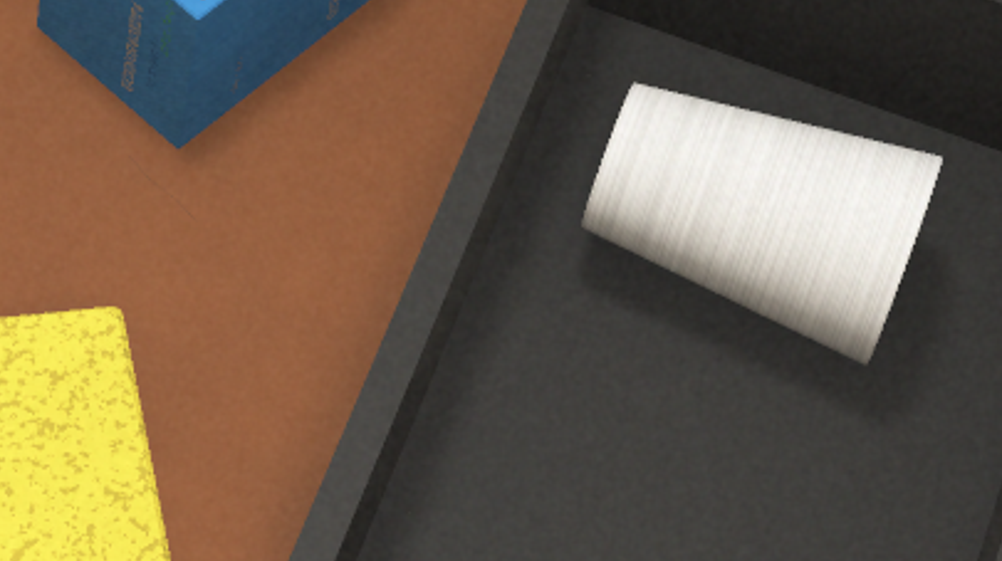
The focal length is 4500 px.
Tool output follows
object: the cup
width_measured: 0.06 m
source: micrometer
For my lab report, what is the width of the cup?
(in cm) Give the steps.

Physical size = 6.0 cm (your figure)
No estimate is needed, so the answer is 6.0 cm.
